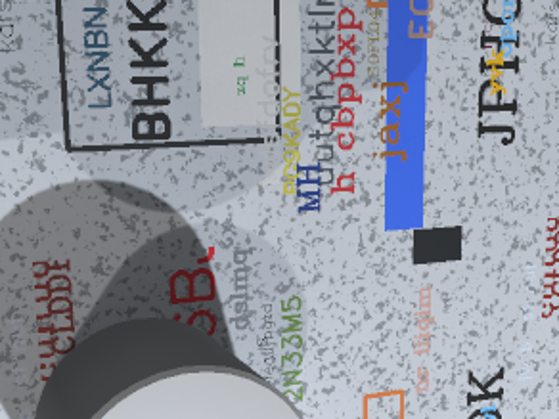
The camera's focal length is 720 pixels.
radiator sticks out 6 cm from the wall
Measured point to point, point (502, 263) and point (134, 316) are 11 cm apart.
